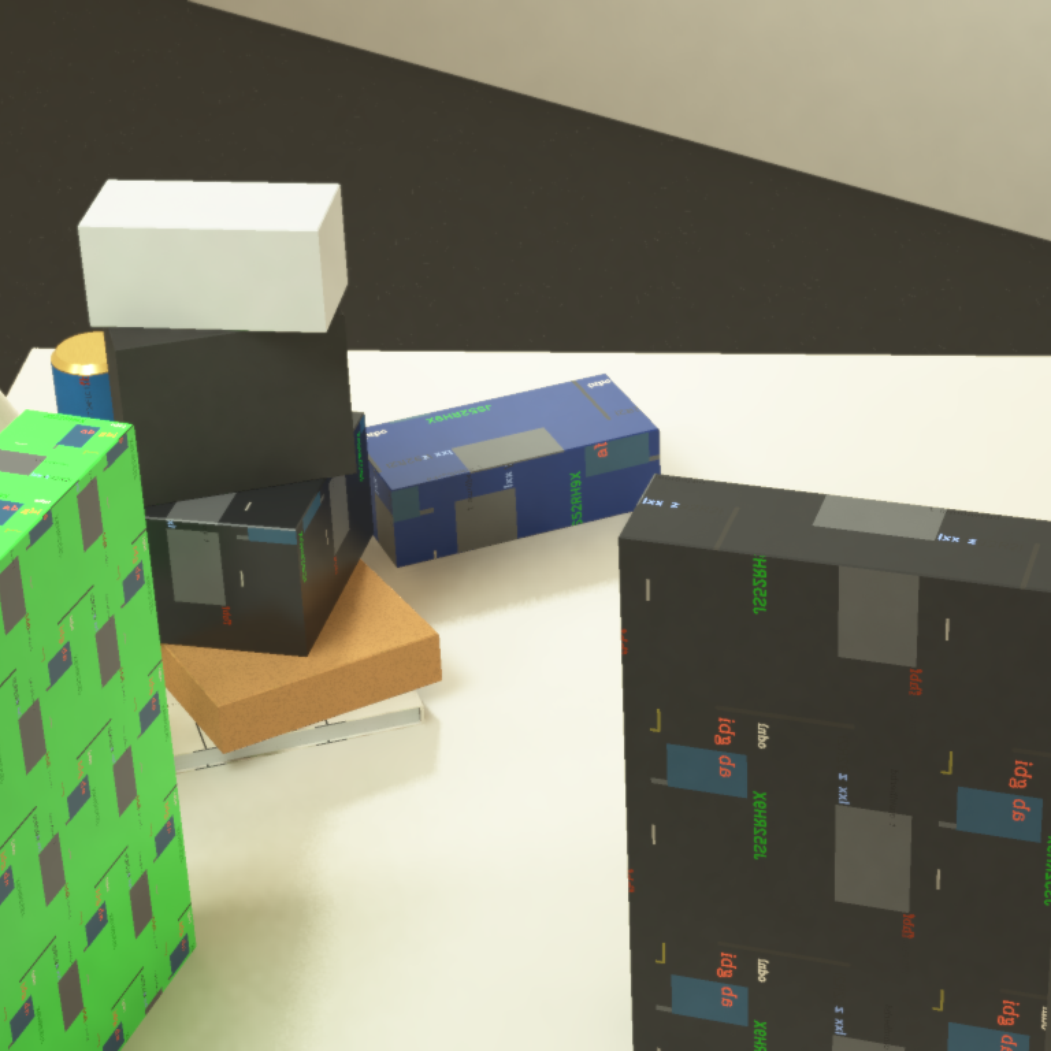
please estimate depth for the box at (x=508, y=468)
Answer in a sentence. The camera is separated from the box at (x=508, y=468) by 1.84 meters.
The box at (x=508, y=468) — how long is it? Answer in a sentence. The overall length of the box at (x=508, y=468) works out to 0.18 meters.
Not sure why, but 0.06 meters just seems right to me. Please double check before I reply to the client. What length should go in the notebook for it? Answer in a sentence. The longest visible dimension of the box at (x=508, y=468) is 0.18 meters.
